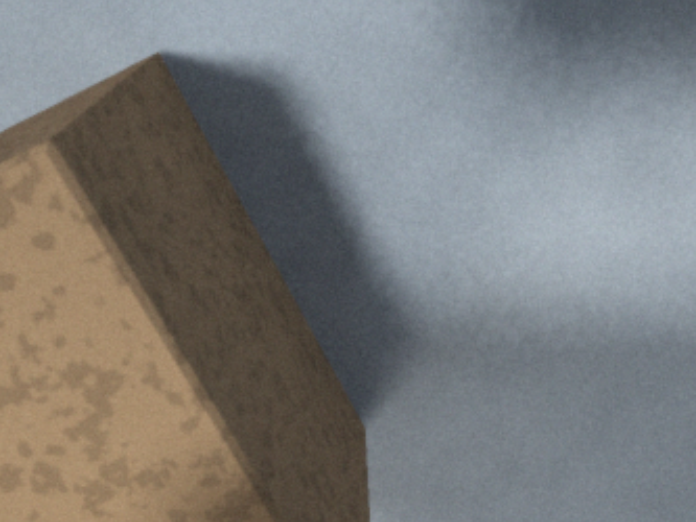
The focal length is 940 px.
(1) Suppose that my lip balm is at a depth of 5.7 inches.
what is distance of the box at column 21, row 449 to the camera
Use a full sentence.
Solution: The camera is separated from the box at column 21, row 449 by 3.8 inches.
